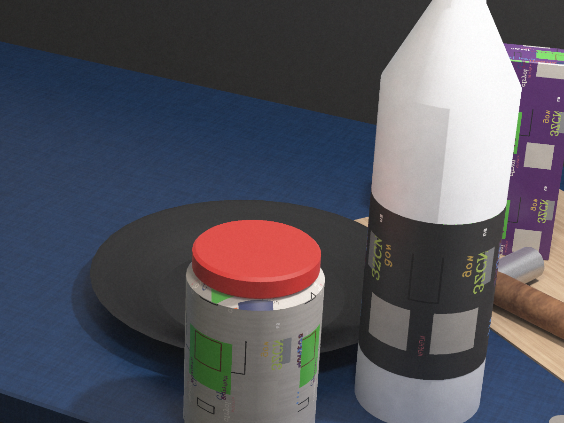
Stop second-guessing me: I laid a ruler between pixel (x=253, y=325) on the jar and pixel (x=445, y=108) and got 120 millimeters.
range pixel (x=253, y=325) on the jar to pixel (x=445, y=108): 120 millimeters
